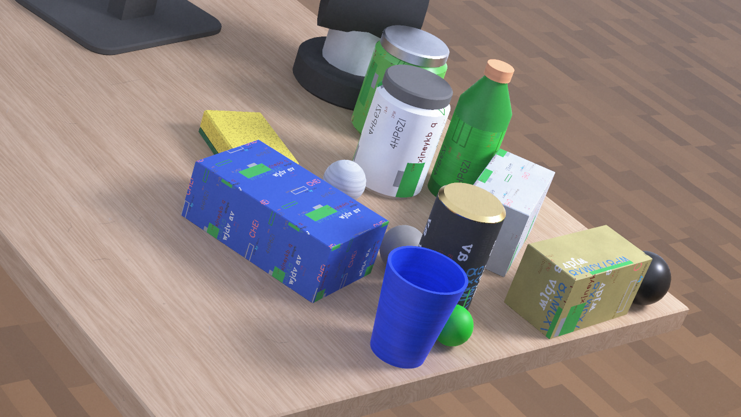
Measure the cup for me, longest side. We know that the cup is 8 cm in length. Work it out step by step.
Physical span = 8.0 cm (from the question)
No estimate is needed, so the answer is 8.0 cm.
